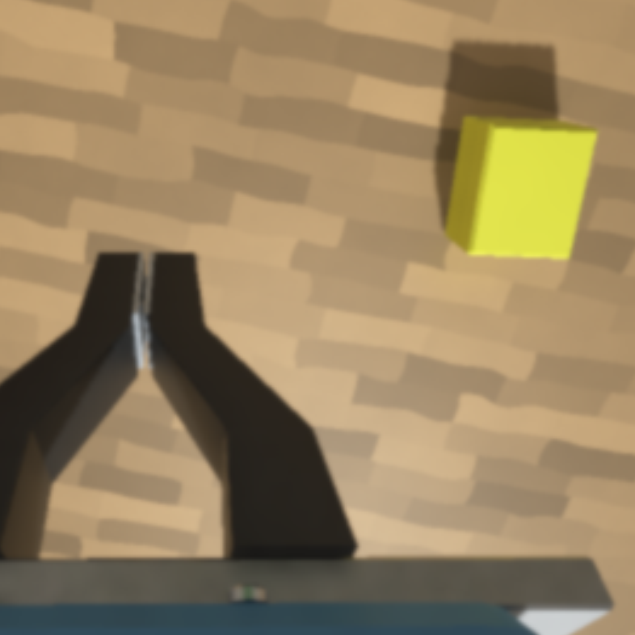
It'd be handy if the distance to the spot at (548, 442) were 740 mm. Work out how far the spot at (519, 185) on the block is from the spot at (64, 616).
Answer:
Roughly 171 mm
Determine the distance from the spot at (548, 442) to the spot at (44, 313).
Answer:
Roughly 212 mm
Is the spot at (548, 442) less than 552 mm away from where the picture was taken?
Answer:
Yes
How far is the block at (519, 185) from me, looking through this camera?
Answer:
Roughly 189 mm
